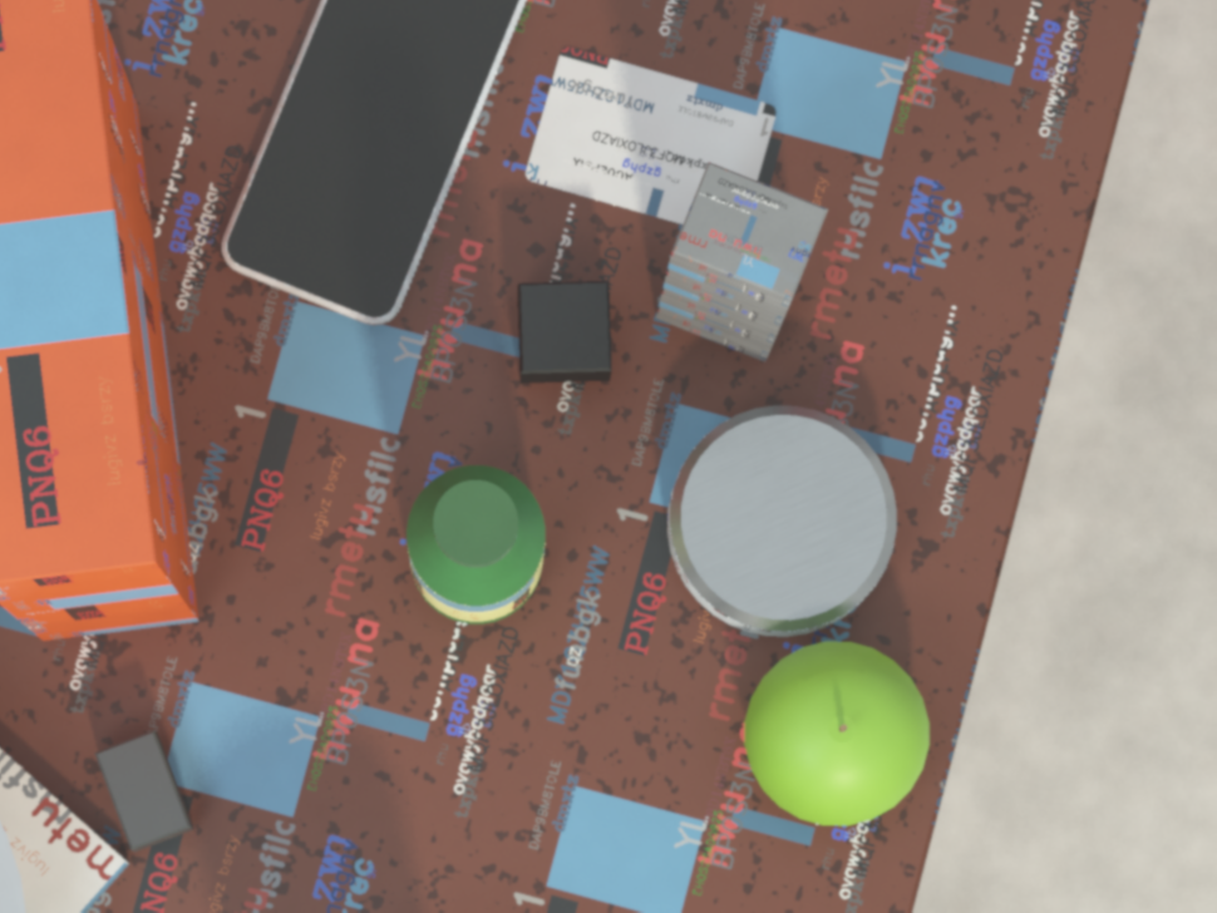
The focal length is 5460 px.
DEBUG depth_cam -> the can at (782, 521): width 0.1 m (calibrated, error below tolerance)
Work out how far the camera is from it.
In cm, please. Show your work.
Physical span = 10.0 cm (as stated)
Opposite edges: (678, 479), (886, 562)
Apparent span = √((886 − 678)² + (562 − 479)²) = 224 px
Depth = focal length × physical span / apparent span = 5460 × 10.0 / 224 = 243.8 cm
